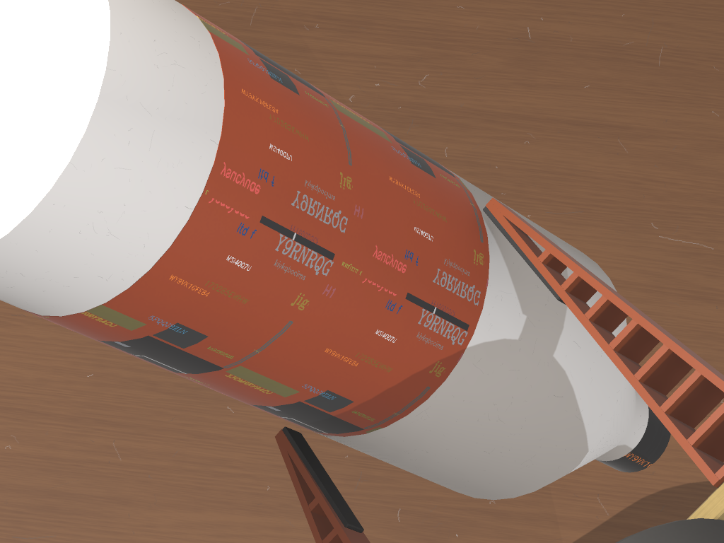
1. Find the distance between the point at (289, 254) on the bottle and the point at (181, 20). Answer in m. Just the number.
0.065
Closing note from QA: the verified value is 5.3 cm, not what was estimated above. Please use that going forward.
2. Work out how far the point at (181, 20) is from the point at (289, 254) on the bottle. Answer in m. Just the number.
0.053
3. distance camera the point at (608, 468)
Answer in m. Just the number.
0.671
